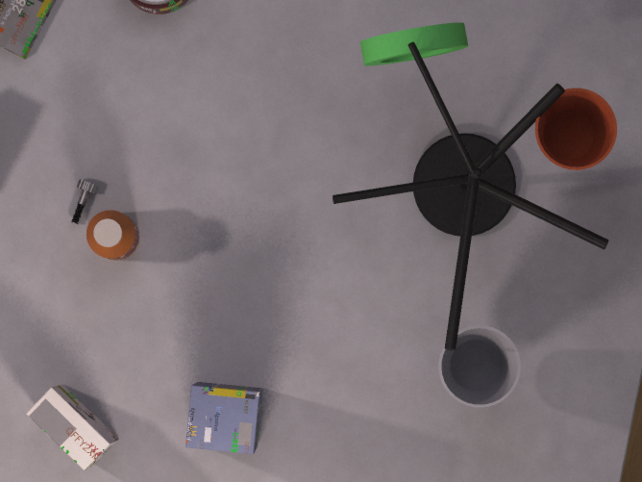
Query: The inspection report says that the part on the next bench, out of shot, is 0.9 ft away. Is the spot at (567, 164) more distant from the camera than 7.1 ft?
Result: Yes
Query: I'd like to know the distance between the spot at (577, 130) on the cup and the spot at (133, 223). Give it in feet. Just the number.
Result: 1.6
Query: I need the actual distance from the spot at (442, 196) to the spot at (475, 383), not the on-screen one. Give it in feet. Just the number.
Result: 0.7
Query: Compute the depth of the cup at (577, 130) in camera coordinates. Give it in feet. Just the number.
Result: 11.7
